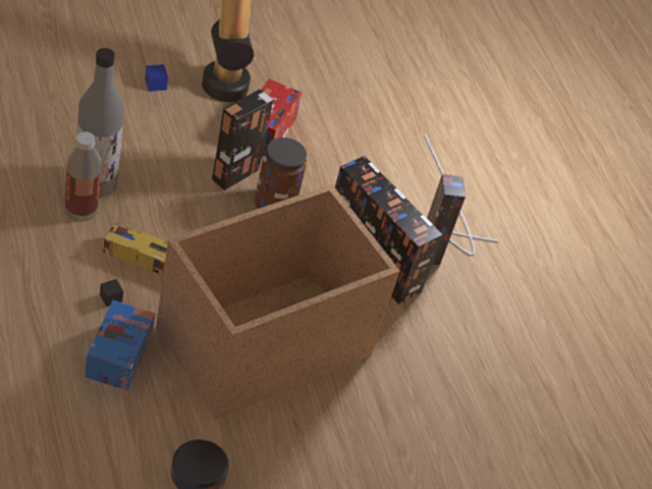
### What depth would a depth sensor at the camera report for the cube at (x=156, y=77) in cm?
The camera is 254 centimetres from the cube at (x=156, y=77).

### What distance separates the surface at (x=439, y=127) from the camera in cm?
Roughly 264 centimetres from the viewpoint.

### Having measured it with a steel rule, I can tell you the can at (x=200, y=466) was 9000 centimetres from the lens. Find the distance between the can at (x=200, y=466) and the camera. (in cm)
I think there's been a mix-up: it looks like 199 centimetres, not 9000 centimetres.

